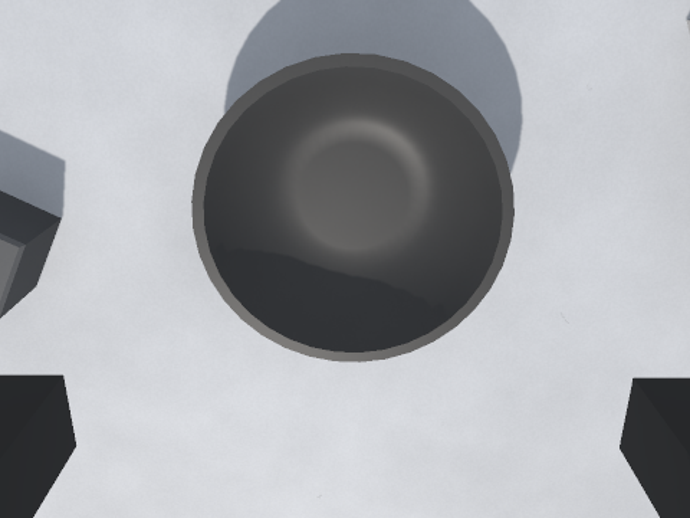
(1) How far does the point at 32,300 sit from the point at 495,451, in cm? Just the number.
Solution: 15.8
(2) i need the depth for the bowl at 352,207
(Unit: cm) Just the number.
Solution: 18.7
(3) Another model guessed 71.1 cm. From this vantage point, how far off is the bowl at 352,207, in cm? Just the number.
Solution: 18.7
